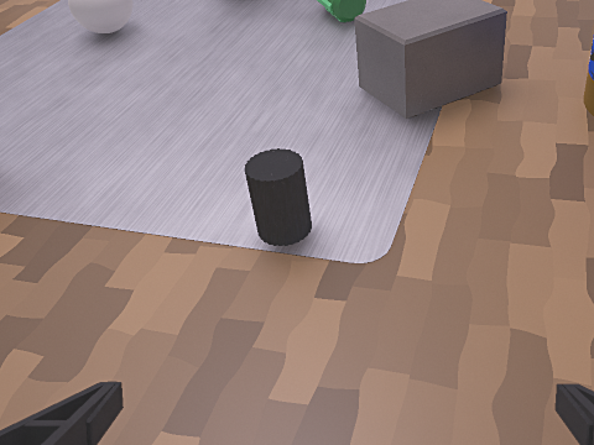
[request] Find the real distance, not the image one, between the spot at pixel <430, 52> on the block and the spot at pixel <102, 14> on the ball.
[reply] Somewhere around 227 mm.
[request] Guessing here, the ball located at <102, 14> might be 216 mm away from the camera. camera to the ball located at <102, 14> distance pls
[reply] 402 mm.
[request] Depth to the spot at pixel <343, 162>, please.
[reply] Approximately 268 mm.
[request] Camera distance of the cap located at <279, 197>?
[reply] Depth: 217 mm.
